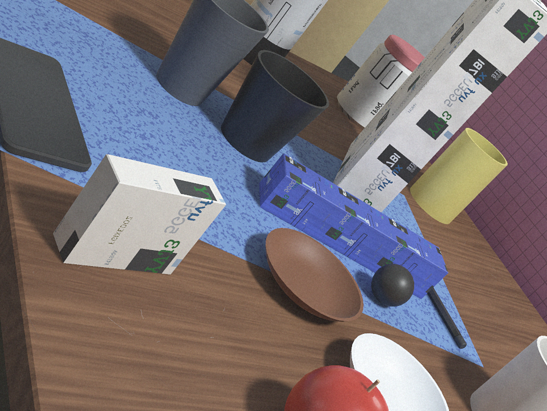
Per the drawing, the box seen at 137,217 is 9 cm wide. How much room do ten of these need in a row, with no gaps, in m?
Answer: 0.9 m
